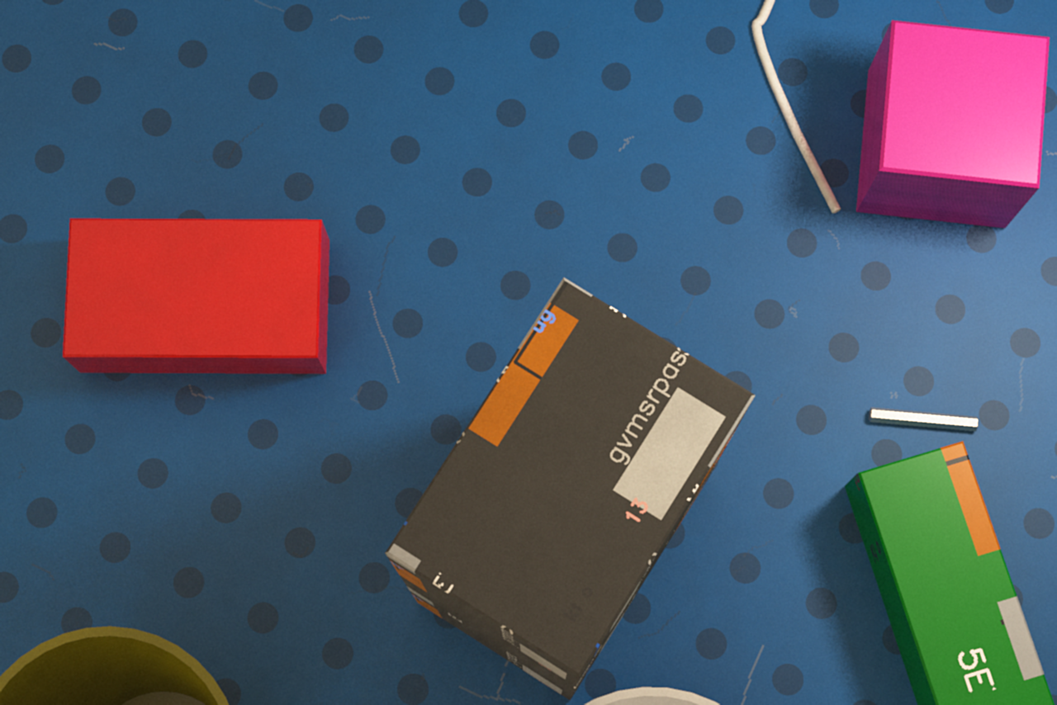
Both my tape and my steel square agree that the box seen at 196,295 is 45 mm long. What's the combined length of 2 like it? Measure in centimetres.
That comes to 9 cm.
